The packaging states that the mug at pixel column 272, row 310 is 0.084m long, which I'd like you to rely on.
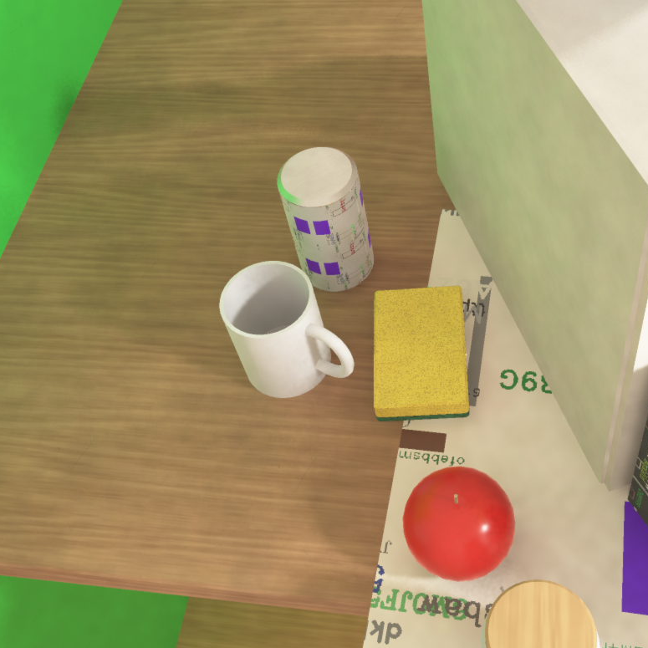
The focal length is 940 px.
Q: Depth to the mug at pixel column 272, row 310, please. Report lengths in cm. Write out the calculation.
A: Real size = 8.4 cm (as stated)
Edges: (255, 264), (309, 389)
Apparent size = √((309 − 255)² + (389 − 264)²) = 136 px
Distance from the camera = focal length × real size / apparent size = 940 × 8.4 / 136 = 58.1 cm
